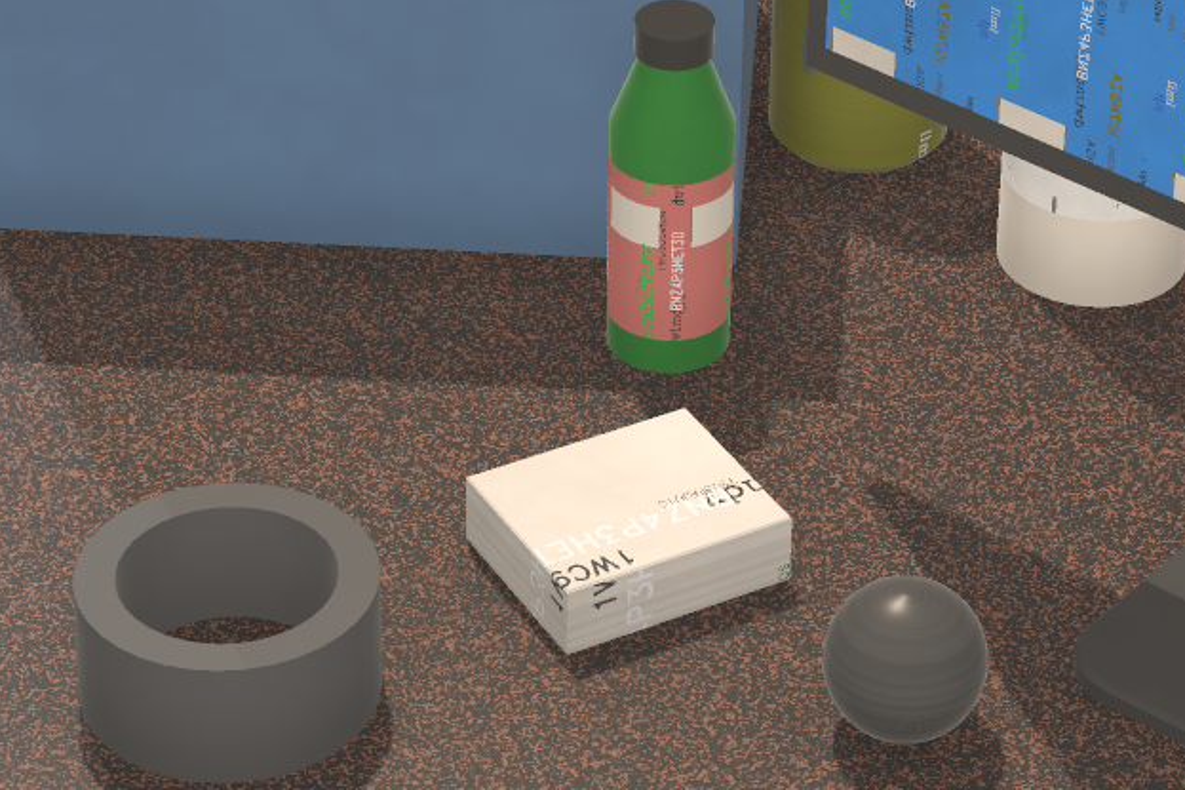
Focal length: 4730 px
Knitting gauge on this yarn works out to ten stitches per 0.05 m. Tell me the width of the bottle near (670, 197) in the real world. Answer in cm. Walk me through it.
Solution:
Depth ≈ 176.6 cm
Edges: (610, 185), (733, 187)
Span in pixels = √((733 - 610)² + (187 - 185)²) = 123 px
Physical span = depth · span in pixels / focal length = 176.6 · 123 / 4730 = 4.6 cm
